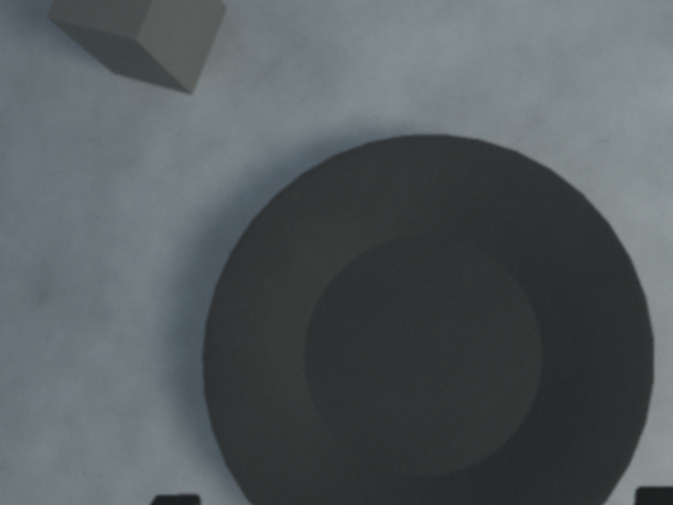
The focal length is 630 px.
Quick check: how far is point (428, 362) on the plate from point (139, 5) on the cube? 19.1 cm.
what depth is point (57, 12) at 29 cm.
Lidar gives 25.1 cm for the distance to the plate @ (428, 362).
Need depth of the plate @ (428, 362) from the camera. 25.1 cm.
